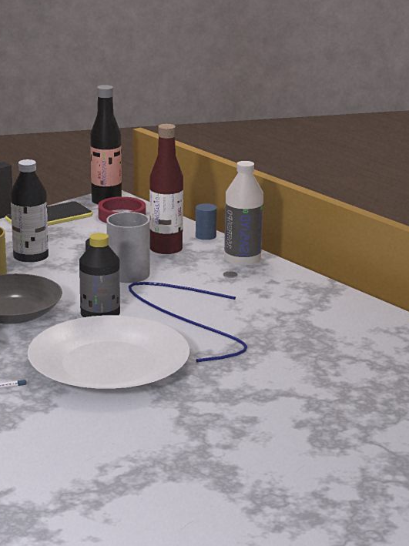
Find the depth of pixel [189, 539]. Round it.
1.6 m
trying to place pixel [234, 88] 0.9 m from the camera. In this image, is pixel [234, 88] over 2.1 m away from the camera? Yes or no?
yes
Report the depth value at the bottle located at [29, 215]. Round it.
2.3 m
